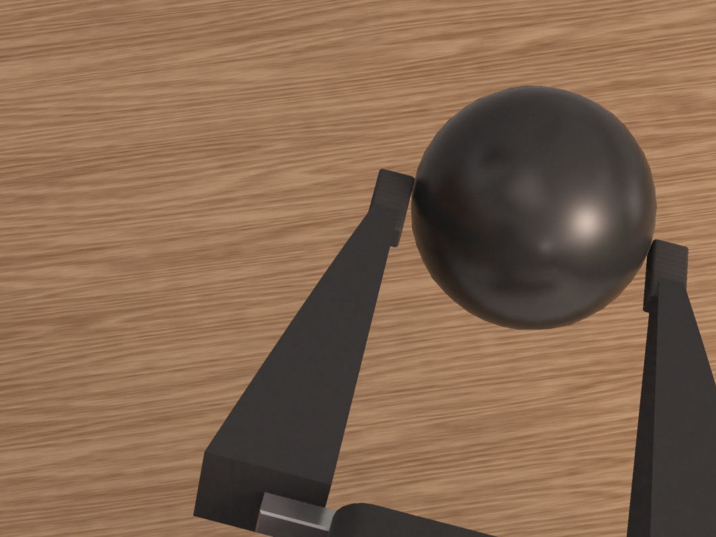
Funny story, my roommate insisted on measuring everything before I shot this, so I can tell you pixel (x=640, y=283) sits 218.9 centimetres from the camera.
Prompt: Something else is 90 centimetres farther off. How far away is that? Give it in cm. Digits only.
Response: 308.9

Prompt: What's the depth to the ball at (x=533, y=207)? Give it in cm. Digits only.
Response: 42.2

